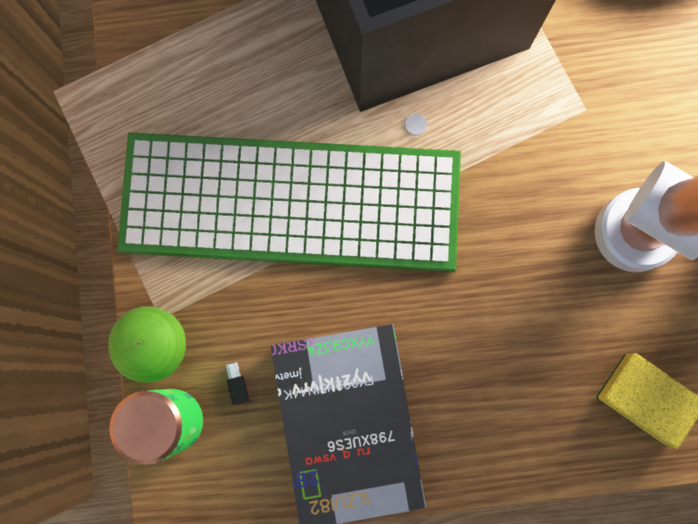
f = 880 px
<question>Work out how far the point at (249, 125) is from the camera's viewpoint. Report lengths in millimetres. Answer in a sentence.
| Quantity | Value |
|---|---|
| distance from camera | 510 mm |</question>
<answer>No need to estimate: it's 510 mm.</answer>
